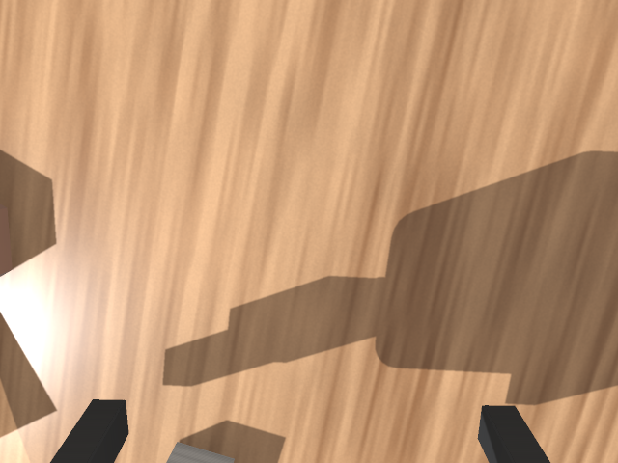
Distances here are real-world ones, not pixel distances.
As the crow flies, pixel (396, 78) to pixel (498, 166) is 1.5 in.
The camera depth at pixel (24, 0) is 5.6 in.
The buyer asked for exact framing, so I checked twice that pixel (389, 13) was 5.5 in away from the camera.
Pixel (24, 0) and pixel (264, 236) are 3.6 in apart.
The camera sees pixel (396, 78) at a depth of 5.6 in.
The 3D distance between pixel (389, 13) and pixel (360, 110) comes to 1 in.
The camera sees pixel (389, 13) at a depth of 5.5 in.
